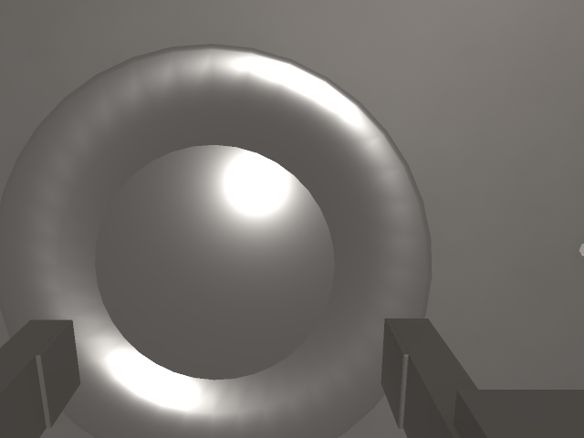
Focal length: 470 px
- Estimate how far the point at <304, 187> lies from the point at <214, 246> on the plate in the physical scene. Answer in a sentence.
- It's about 62 millimeters.
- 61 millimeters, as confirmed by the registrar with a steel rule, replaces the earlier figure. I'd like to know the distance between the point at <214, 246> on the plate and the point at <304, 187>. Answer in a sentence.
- I get 61 millimeters.
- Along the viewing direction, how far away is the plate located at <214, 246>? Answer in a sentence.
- It's 266 millimeters away.
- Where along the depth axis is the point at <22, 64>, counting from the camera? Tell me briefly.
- 252 millimeters.
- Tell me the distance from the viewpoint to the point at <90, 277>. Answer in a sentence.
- It's 264 millimeters away.
